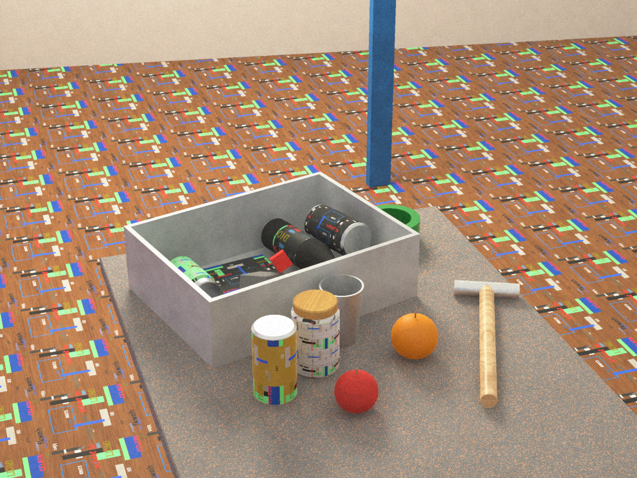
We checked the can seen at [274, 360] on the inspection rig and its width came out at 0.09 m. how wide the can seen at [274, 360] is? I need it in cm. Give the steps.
Real size = 9.0 cm (given)
No estimate is needed, so the answer is 9.0 cm.
